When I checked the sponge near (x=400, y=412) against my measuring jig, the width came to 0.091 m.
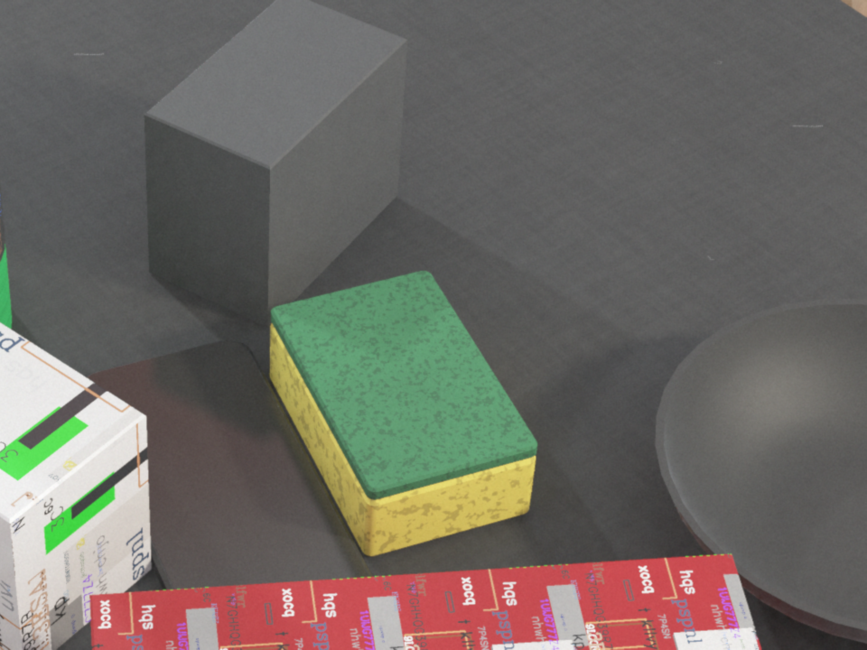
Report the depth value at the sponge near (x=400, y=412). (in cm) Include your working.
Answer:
Physical size = 9.1 cm (your figure)
Edge pixels: (312, 456), (486, 364)
Size in the image = sqrt((486 - 312)^2 + (456 - 364)^2) = 197 px
Focal length ≈ 2340 px
Depth = focal length * physical size / size in the image = 2340 * 9.1 / 197 = 108.1 cm
